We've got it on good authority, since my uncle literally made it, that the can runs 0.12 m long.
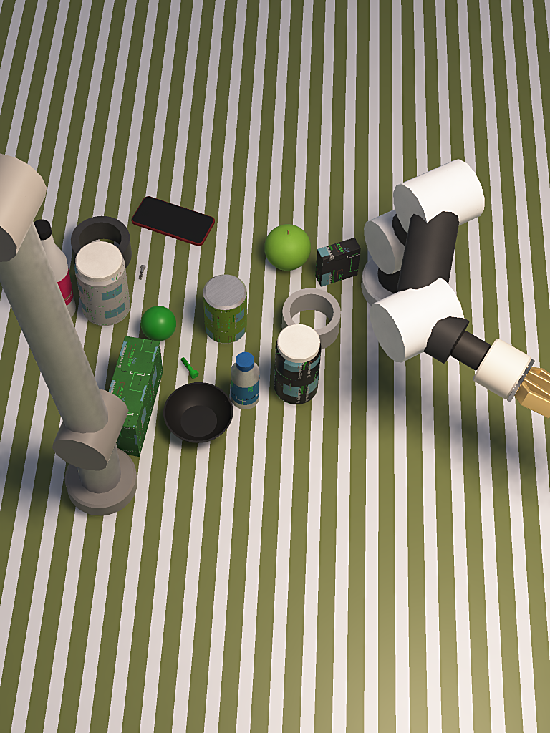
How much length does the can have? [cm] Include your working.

Real size = 12.0 cm, as given
There's nothing to calculate: the length is 12.0 cm.
